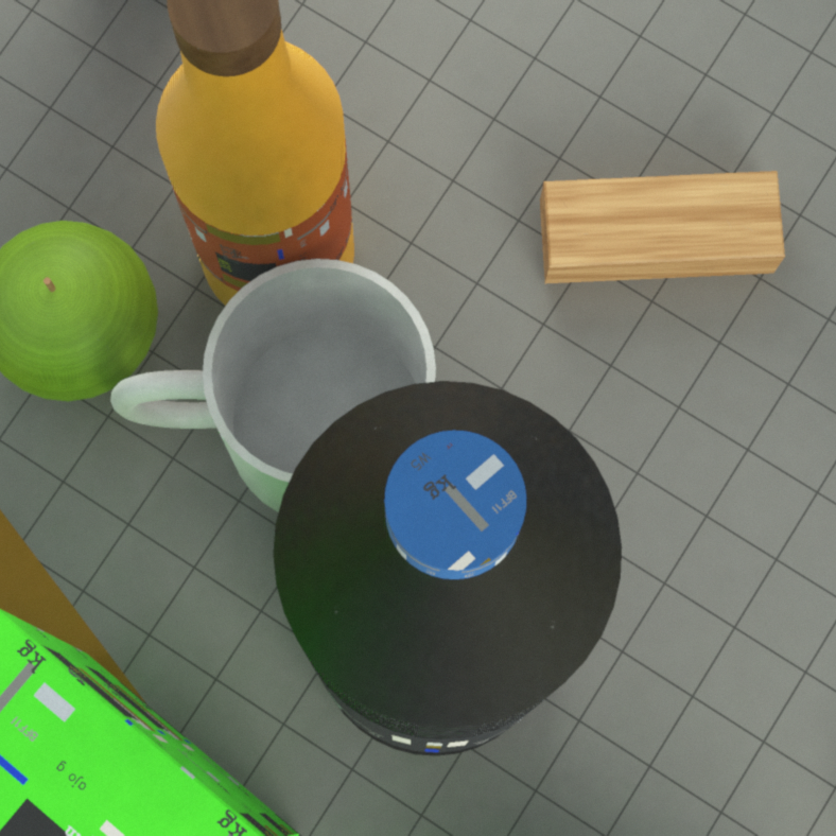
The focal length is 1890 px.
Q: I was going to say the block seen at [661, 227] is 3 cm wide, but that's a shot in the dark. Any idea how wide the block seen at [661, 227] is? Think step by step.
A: Depth ≈ 71.5 cm
Opposite edges: (659, 176), (664, 277)
Size in the image = √((664 − 659)² + (277 − 176)²) = 101 px
Physical size = depth × size in the image ÷ focal length = 71.5 × 101 ÷ 1890 = 3.8 cm
